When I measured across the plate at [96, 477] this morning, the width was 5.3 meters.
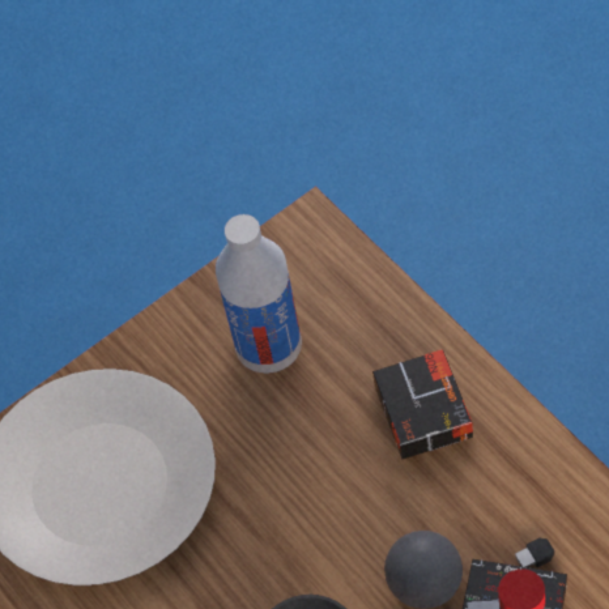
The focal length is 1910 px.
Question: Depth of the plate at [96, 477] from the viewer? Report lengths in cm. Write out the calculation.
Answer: 5.3 meters can't be right, so I'll go by the picture.
True span ≈ 21.6 cm
Edge pixels: (12, 560), (179, 393)
Span in the image = √((179 - 12)² + (560 - 393)²) = 236 px
Distance = focal length × true span / span in the image = 1910 × 21.6 / 236 = 174.8 cm
